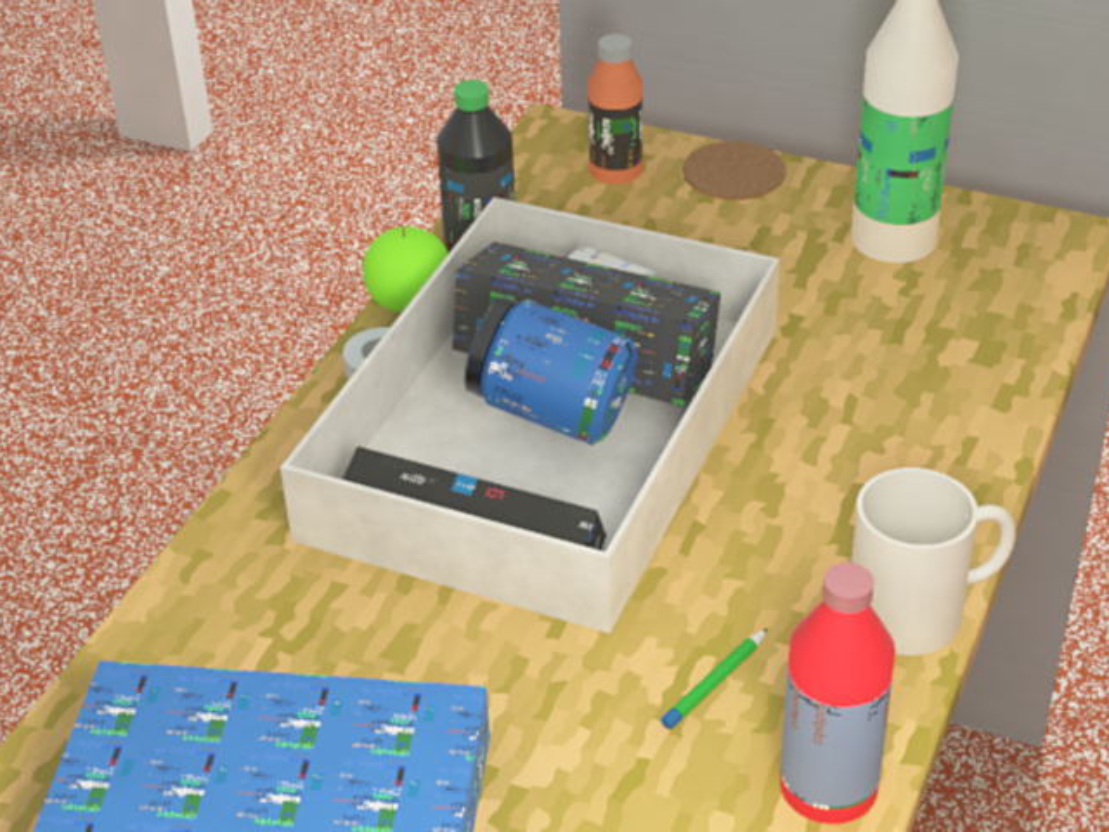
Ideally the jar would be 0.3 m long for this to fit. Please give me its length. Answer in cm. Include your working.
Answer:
Depth ≈ 147.6 cm
Opposite edges: (473, 340), (624, 397)
Span in the image = sqrt((624 - 473)^2 + (397 - 340)^2) = 161 px
Focal length ≈ 1950 px
True span = depth * span in the image / focal length = 147.6 * 161 / 1950 = 12.2 cm
